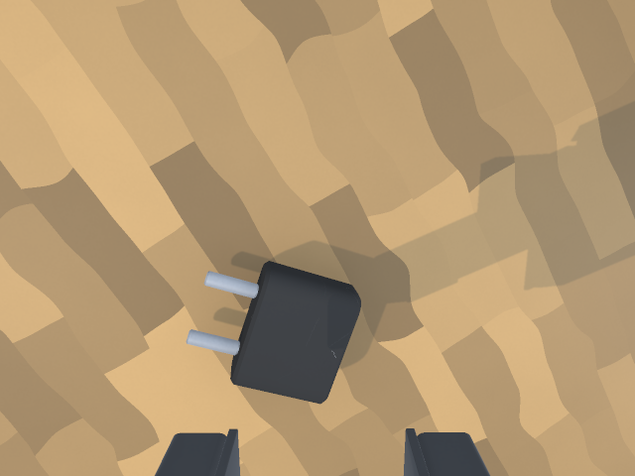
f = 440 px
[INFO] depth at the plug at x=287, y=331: 12.6 centimetres
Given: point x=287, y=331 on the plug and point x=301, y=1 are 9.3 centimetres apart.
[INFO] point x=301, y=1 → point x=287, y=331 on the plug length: 9.3 centimetres
